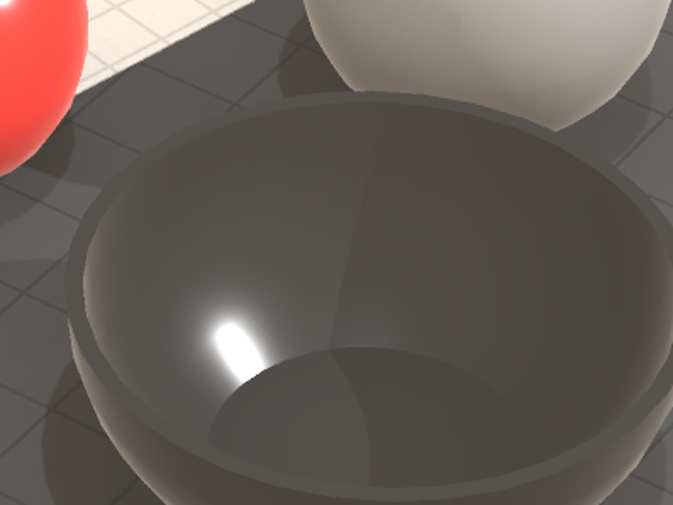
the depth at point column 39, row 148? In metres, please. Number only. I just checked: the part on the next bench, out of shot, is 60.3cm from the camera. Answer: 0.855
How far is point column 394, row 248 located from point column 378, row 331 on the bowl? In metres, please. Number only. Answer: 0.014
